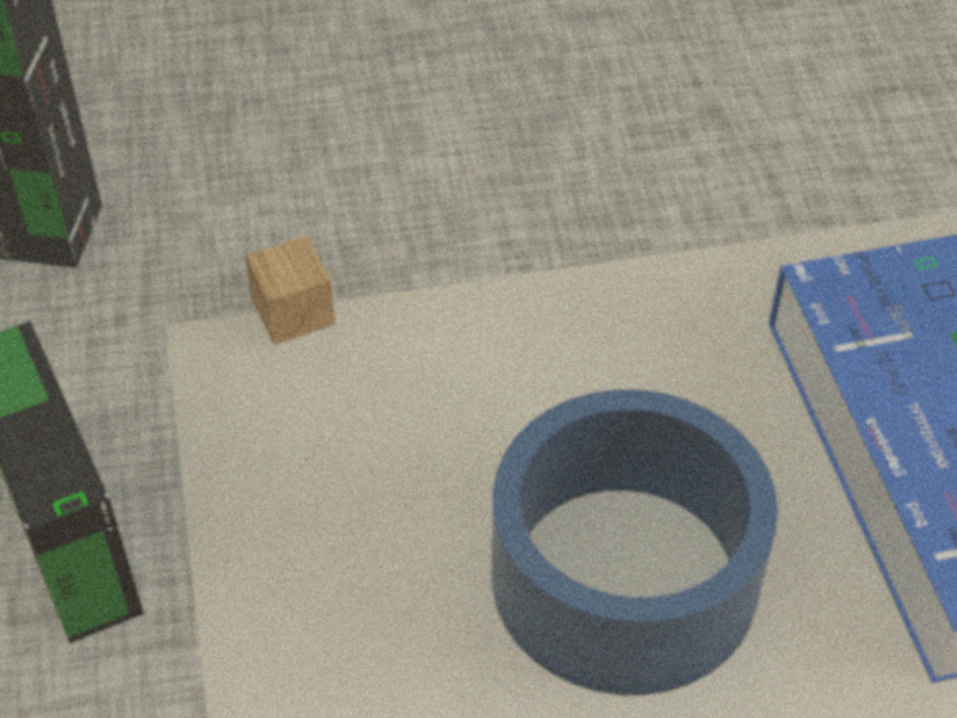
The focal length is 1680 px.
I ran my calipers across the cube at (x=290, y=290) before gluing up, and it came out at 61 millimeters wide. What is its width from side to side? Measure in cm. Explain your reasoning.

Real span ≈ 6.1 cm (from the question)
There's nothing to calculate: the width is 6.1 cm.
